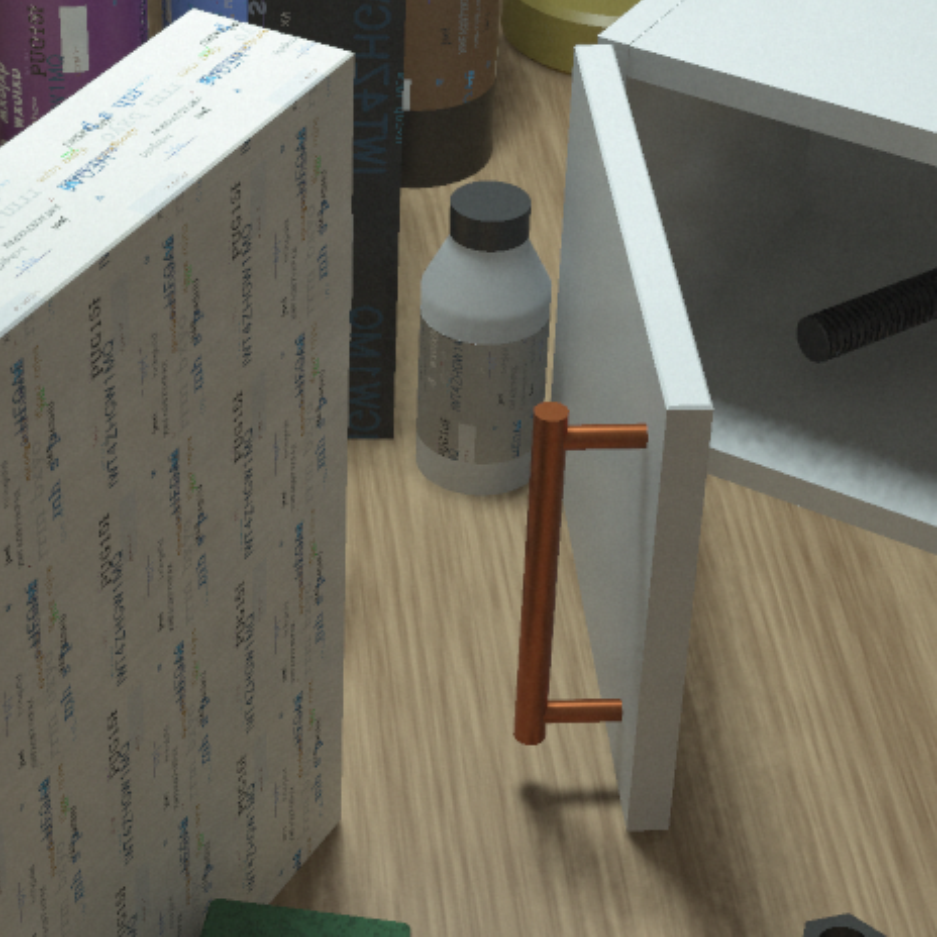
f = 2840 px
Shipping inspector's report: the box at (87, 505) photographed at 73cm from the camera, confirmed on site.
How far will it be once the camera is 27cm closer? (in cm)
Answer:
That comes to 46cm.
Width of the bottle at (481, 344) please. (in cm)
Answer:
4.8cm
